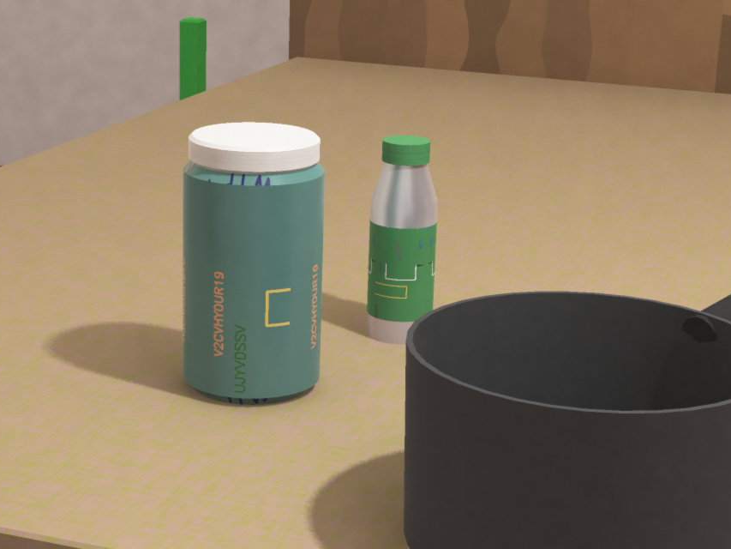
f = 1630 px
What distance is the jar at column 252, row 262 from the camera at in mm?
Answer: 893 millimeters
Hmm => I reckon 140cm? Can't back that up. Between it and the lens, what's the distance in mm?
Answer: 893 millimeters
